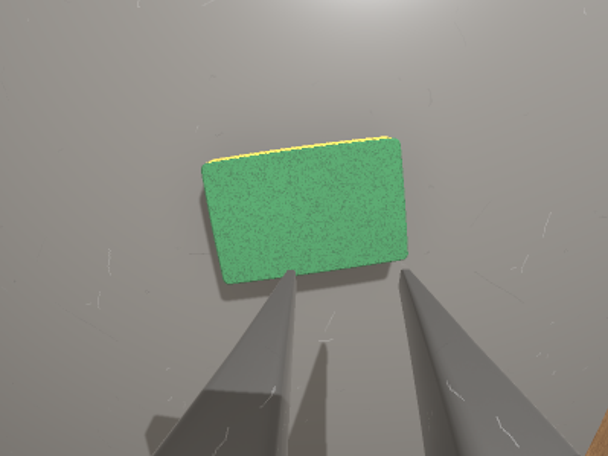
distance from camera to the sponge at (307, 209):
20.5 centimetres
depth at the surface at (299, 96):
21.2 centimetres
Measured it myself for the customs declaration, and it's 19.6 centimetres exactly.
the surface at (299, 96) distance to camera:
19.6 centimetres
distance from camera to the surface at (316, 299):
23 centimetres
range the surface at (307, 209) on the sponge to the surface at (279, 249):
2.5 centimetres
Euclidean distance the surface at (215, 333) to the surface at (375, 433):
15.2 centimetres
